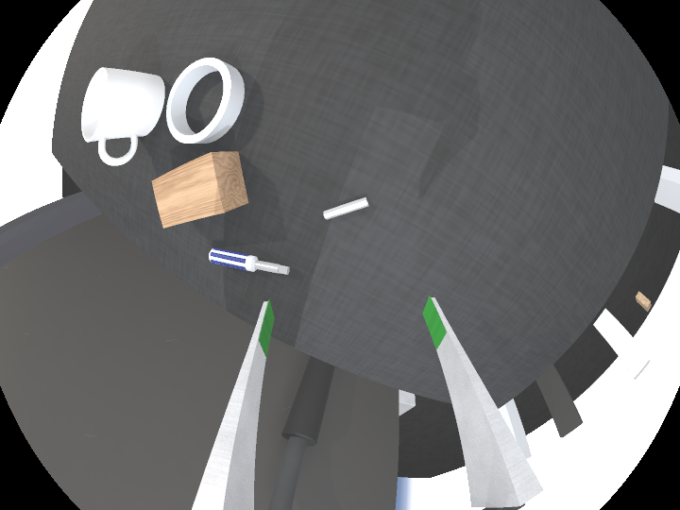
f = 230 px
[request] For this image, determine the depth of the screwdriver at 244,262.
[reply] 8.8 inches.
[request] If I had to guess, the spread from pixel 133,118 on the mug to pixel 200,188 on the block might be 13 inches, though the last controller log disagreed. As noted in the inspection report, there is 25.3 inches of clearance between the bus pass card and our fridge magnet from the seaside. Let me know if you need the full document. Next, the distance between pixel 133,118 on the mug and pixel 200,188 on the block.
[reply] 6 inches.
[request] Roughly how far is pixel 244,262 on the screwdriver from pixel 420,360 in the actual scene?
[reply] 9.8 inches.
